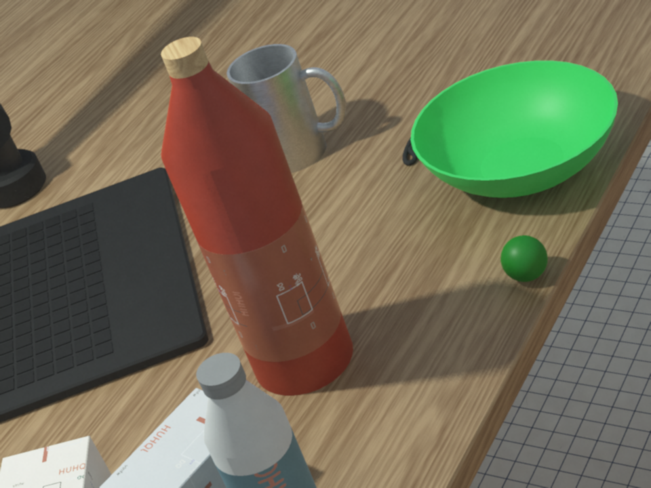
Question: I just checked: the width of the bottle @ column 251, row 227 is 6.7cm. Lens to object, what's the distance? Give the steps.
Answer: Physical size = 6.7 cm (given)
Edge pixels: (194, 234), (299, 196)
Size in the image = sqrt((299 - 194)^2 + (234 - 196)^2) = 112 px
Focal length ≈ 1240 px
Depth = focal length * physical size / size in the image = 1240 * 6.7 / 112 = 74.2 cm
